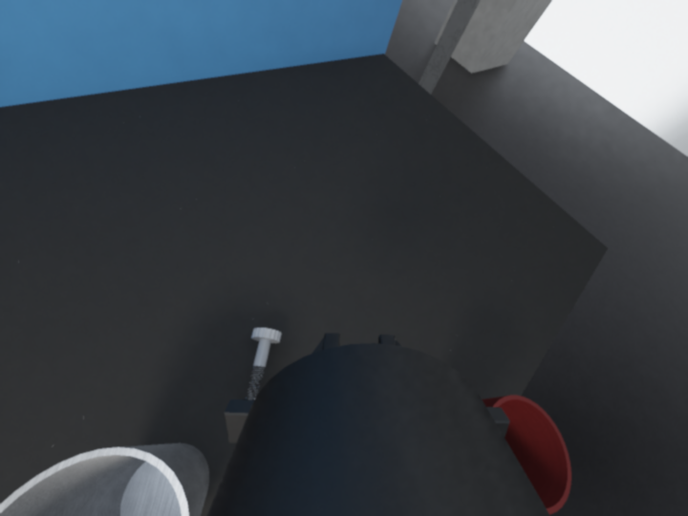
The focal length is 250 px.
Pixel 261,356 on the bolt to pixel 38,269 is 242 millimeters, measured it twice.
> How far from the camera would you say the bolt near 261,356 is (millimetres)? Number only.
249
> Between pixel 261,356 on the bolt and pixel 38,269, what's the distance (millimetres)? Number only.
242
